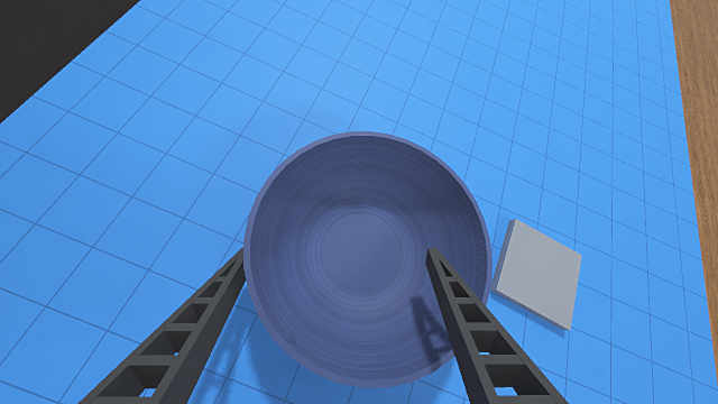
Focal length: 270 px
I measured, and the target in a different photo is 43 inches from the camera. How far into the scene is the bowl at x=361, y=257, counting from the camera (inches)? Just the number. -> 7
